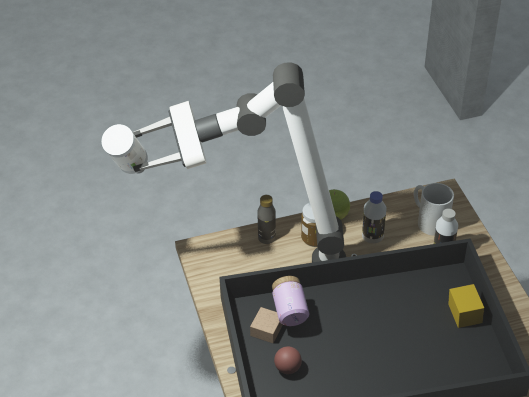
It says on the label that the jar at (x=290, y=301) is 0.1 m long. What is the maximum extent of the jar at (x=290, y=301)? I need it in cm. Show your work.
Physical span = 10.0 cm, as given
So the length is 10.0 cm.
